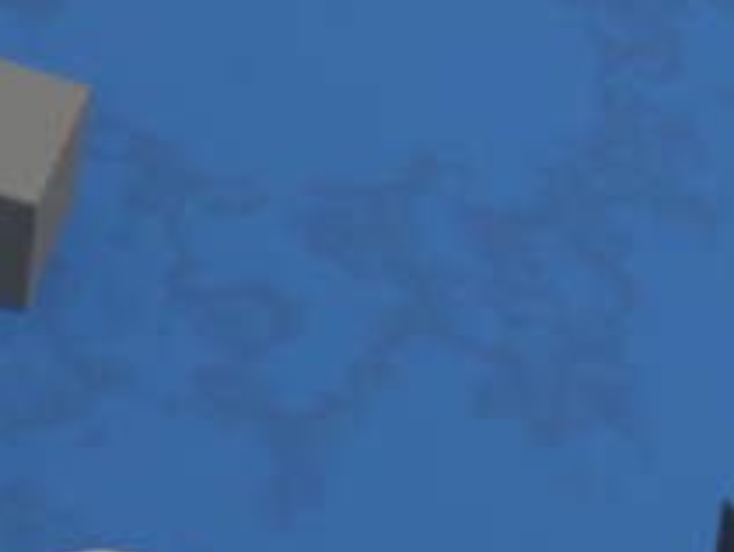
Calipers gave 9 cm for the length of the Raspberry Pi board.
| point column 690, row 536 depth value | 24 cm |
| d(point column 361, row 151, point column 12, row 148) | 10 cm |
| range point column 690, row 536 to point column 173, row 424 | 11 cm |
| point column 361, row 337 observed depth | 24 cm |
